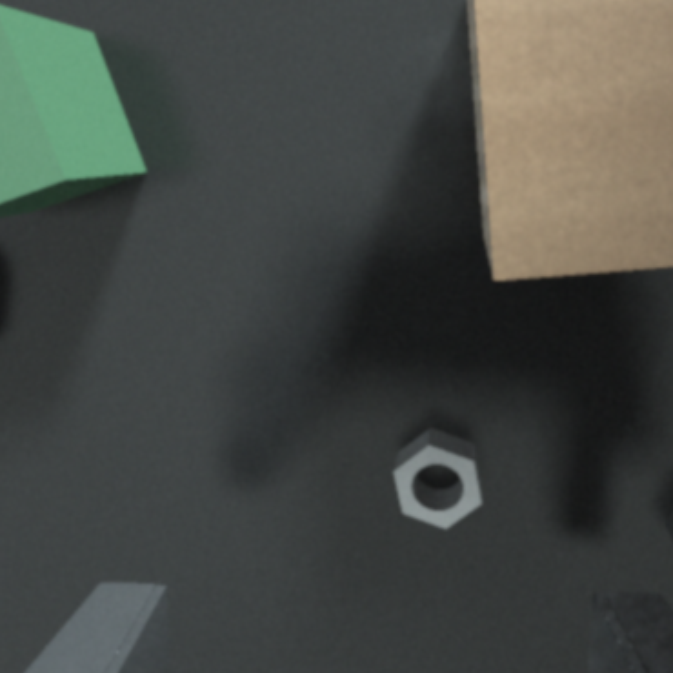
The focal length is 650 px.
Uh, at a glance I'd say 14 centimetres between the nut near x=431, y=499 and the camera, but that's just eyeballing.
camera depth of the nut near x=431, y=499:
10.9 centimetres
